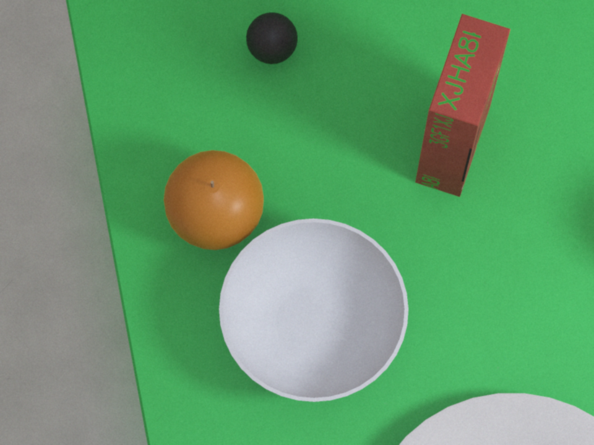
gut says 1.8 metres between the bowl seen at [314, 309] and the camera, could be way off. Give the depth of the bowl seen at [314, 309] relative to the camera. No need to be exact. It's roughly 1.9 metres from the lens.
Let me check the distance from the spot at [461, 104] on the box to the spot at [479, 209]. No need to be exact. approx 0.2 metres
